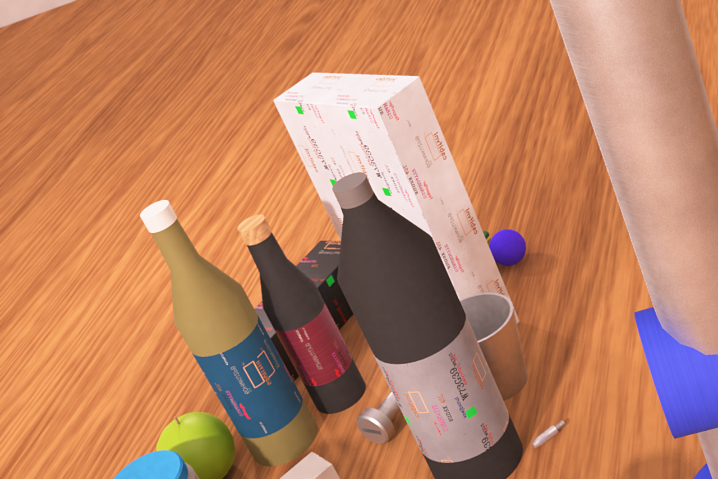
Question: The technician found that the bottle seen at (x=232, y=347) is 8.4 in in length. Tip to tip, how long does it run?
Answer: 8.4 in

